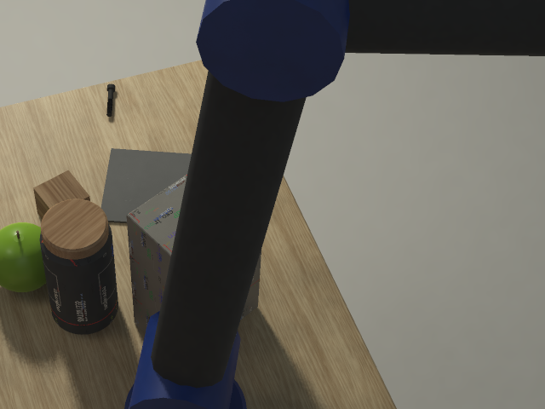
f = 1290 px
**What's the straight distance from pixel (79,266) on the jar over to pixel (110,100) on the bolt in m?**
Just about 0.328 metres.

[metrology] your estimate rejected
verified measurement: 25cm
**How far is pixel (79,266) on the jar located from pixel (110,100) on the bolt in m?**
Using the given value, 0.25 metres.

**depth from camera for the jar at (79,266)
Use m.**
The depth is 0.884 metres.

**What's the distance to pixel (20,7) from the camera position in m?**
1.833 metres.

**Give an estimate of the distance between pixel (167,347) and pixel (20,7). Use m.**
1.14 metres

